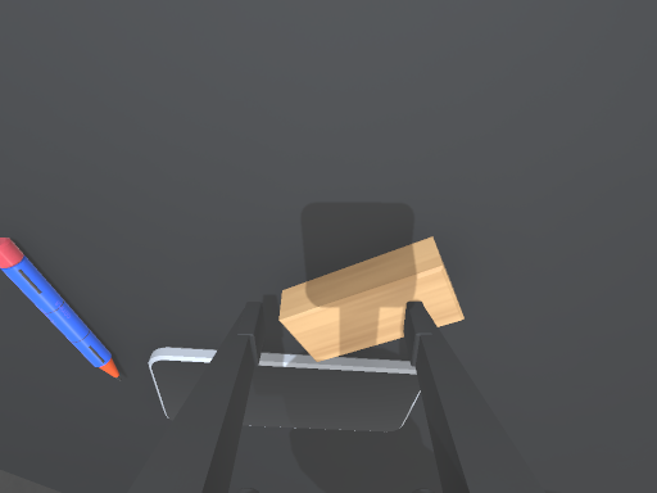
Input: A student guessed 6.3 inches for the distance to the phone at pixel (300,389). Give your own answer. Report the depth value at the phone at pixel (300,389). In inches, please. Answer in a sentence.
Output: Along the camera's viewing axis, the phone at pixel (300,389) is 8.6 inches out.
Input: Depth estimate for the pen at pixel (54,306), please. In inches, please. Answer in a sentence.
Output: The pen at pixel (54,306) sits 6.8 inches from the camera.
